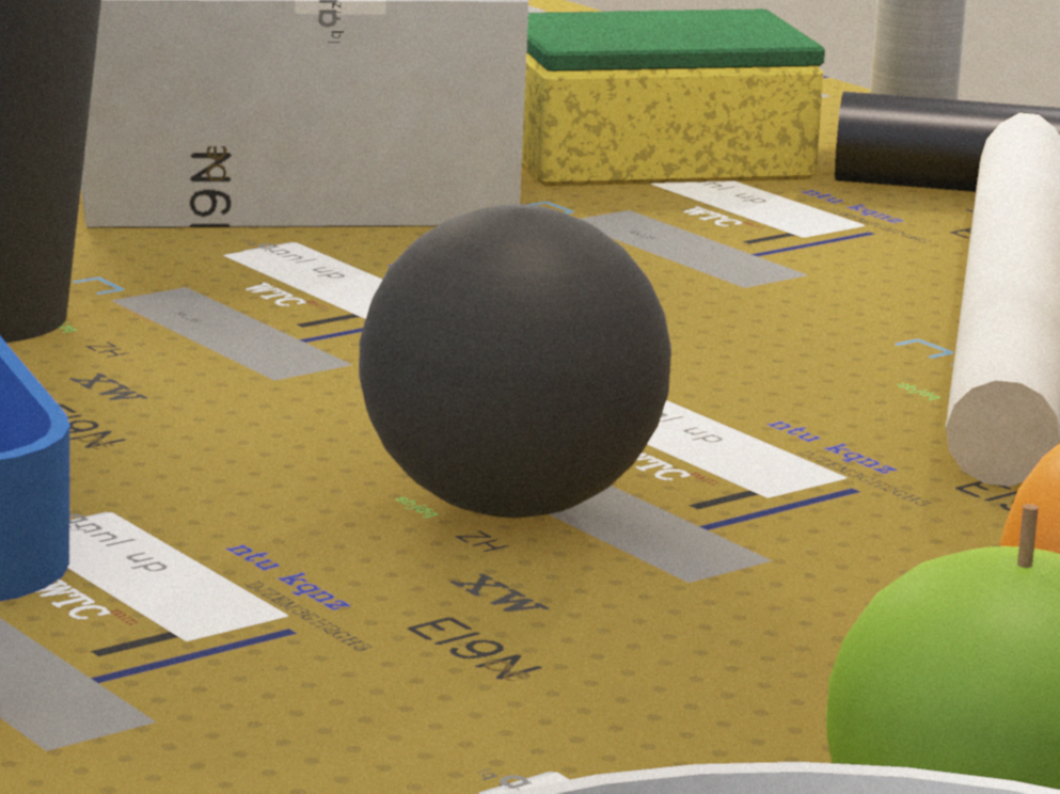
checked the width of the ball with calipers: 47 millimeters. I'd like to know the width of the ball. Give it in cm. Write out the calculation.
Physical span ≈ 4.7 cm (your figure)
No estimate is needed, so the answer is 4.7 cm.
